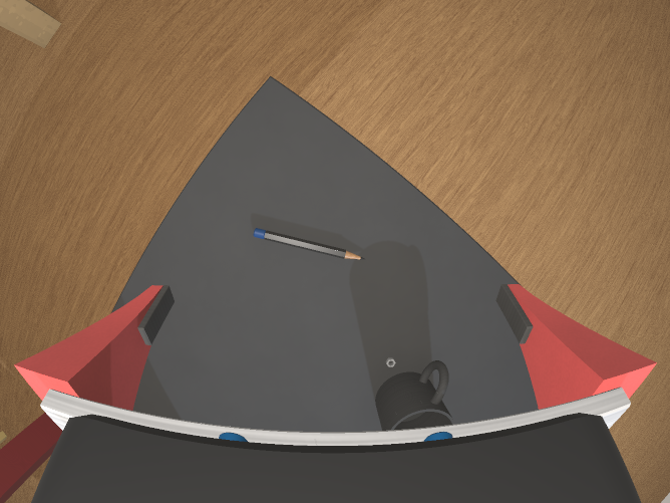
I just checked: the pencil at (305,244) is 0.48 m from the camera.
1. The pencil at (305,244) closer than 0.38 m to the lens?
no
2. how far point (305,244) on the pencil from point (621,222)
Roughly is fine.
~2.21 m
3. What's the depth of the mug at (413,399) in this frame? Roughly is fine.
~0.44 m
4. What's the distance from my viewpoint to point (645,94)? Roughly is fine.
~1.49 m
